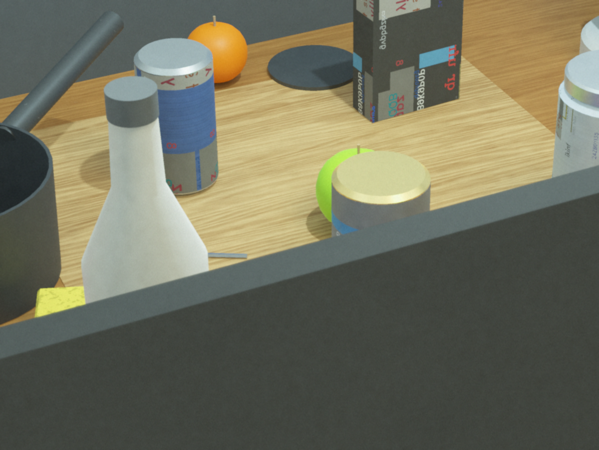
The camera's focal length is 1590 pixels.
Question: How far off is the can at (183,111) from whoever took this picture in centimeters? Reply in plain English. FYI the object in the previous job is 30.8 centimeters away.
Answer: The camera is separated from the can at (183,111) by 132.6 centimeters.

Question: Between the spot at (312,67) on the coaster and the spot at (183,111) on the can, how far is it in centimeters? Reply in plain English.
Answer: The distance from the spot at (183,111) on the can to the spot at (312,67) on the coaster is 27 centimeters.

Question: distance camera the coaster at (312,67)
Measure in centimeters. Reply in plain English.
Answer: The coaster at (312,67) is at a depth of 156.6 centimeters.

